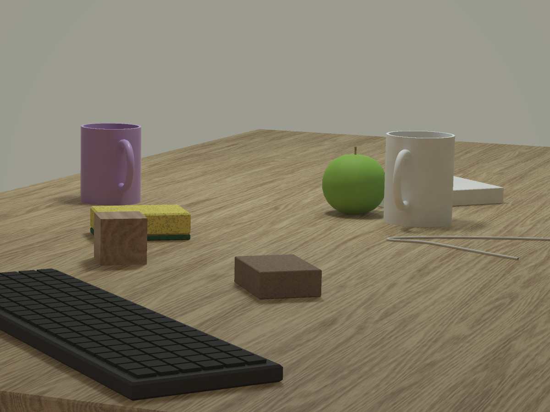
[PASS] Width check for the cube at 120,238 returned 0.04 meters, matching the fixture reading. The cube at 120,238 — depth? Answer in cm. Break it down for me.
Real size = 4.0 cm (from the question)
Edge pixels: (94, 238), (146, 238)
Size in pixels = 146 - 94 = 52 px
Focal length: about 1690 px
Depth = focal length * real size / size in pixels = 1690 * 4.0 / 52 = 130.0 cm
